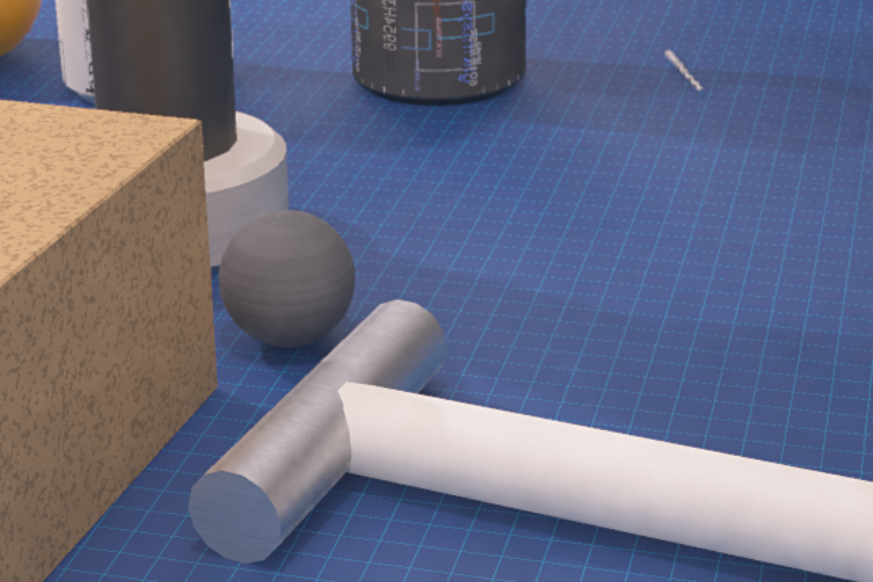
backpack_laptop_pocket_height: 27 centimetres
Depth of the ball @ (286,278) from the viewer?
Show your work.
Physical span: about 4.1 cm
Edge pixels: (220, 278), (354, 278)
Span in pixels = 354 - 220 = 134 px
Focal length: about 2010 px
Distance = focal length * physical span / span in pixels = 2010 * 4.1 / 134 = 61.5 cm
